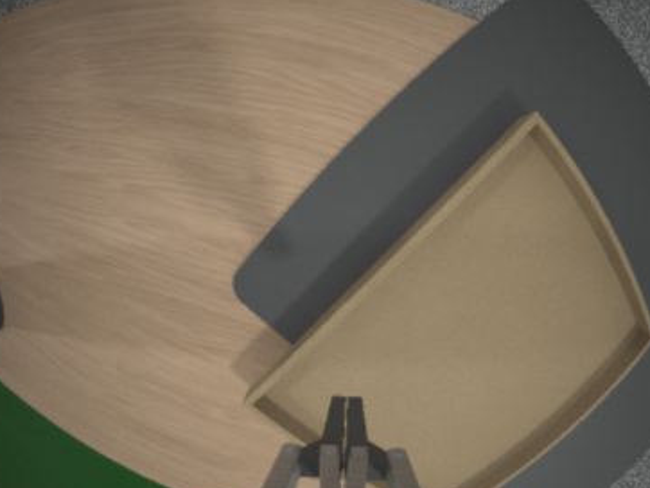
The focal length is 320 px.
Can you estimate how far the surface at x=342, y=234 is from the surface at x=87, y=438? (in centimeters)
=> Around 40.9 cm.
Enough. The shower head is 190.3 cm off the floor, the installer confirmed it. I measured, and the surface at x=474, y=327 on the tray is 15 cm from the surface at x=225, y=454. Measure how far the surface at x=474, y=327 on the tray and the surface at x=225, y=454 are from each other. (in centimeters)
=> 15 cm.
